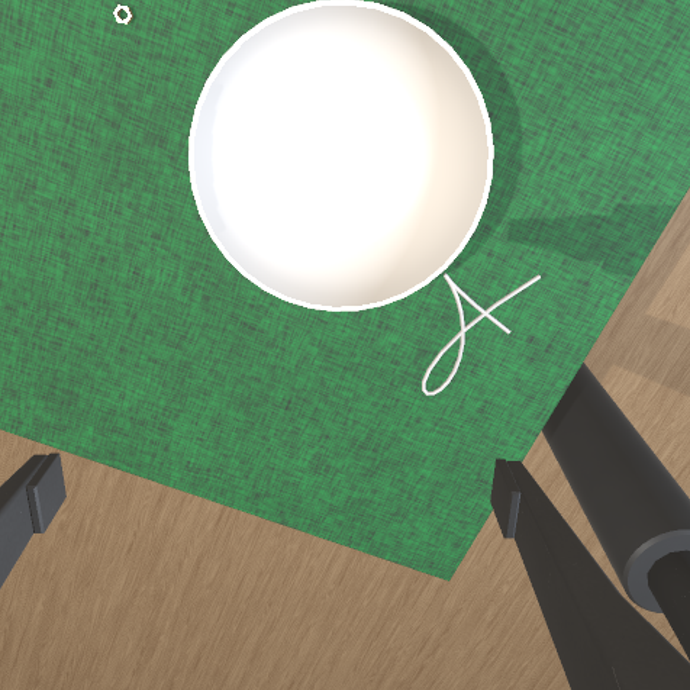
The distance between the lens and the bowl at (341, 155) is 45 centimetres.
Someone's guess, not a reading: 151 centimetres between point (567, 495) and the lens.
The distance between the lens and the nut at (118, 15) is 41 centimetres.
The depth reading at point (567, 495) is 144 centimetres.
